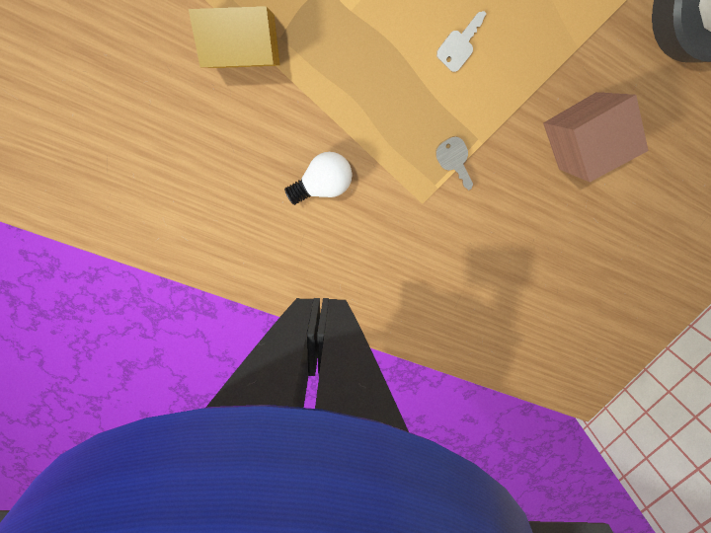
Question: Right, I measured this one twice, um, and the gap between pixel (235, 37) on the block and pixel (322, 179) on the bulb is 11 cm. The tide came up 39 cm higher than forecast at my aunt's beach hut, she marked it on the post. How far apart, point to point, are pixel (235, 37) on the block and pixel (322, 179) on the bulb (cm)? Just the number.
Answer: 11

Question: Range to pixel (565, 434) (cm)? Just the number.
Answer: 144.9

